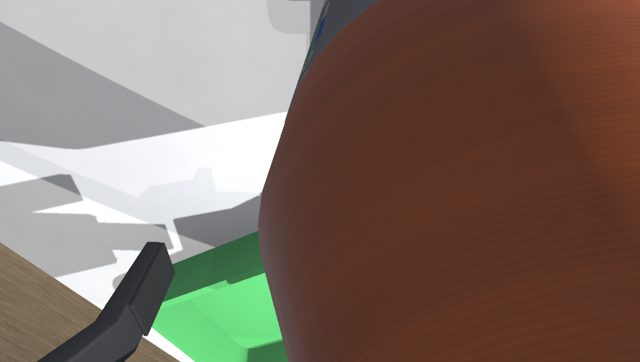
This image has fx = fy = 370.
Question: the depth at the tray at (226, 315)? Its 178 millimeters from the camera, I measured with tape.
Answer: 178 millimeters

